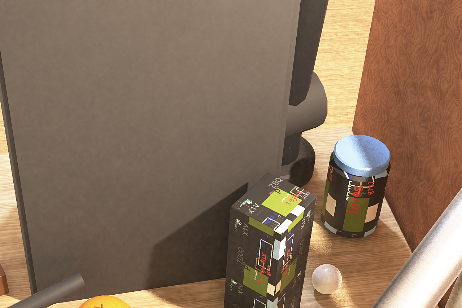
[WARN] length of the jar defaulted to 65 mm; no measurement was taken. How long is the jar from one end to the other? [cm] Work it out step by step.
Distance ≈ 113.8 cm
Endpoints: (347, 237), (364, 135)
Apparent span = √((364 − 347)² + (237 − 135)²) = 103 px
Focal length ≈ 810 px
Physical span = distance × apparent span / focal length = 113.8 × 103 / 810 = 14.5 cm
